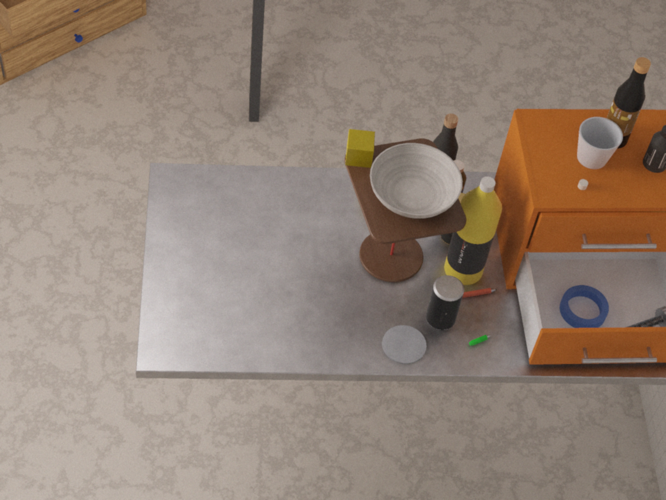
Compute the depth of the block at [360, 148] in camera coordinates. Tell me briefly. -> Maybe 266 cm.
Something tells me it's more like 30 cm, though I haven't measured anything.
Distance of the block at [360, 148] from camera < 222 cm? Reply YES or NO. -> NO
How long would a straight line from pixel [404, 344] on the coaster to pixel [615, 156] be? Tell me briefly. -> I get 60 cm.
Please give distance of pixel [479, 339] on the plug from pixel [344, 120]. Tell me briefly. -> It comes to 170 cm.
